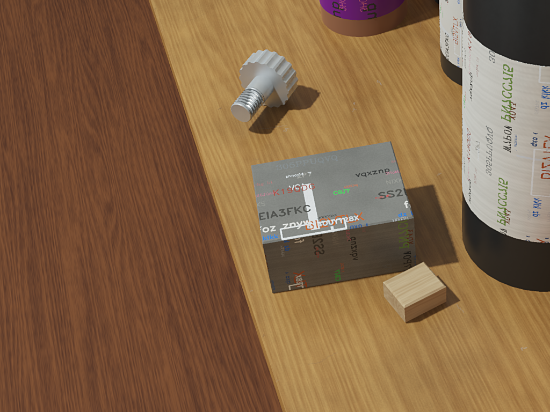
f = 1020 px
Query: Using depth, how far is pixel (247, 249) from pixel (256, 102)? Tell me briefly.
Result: The straight-line distance between pixel (247, 249) and pixel (256, 102) is 11.3 cm.
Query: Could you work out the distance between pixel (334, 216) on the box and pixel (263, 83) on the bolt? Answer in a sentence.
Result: Taking depth into account, pixel (334, 216) on the box and pixel (263, 83) on the bolt are 15.2 cm apart.
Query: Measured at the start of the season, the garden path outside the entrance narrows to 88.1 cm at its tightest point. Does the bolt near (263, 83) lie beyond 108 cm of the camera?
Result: no
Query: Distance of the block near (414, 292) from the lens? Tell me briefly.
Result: The block near (414, 292) is at a depth of 55.2 cm.
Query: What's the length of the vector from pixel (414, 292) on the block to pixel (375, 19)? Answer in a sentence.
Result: Between pixel (414, 292) on the block and pixel (375, 19), the distance is 25.5 cm.
